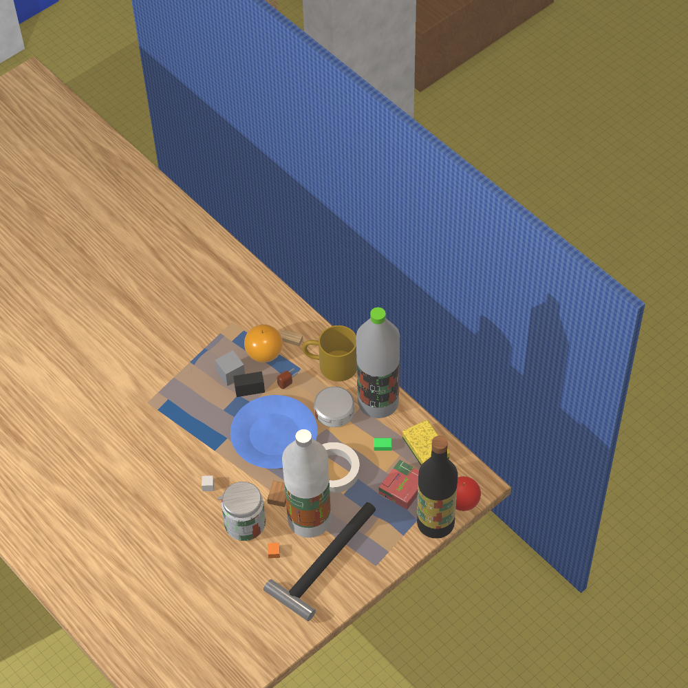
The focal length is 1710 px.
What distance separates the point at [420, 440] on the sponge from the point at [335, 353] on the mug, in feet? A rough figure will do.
~1 foot
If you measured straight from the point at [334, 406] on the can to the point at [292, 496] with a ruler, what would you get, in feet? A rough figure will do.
~1 foot
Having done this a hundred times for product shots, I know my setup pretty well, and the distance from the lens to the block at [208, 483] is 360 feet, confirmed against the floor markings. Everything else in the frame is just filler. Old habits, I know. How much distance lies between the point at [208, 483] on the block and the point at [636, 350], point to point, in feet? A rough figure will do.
~5 feet
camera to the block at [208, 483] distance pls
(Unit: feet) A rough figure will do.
I think there's been a mix-up: it looks like 11 feet, not 360 feet.
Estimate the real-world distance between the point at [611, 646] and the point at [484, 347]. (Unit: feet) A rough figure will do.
~3 feet
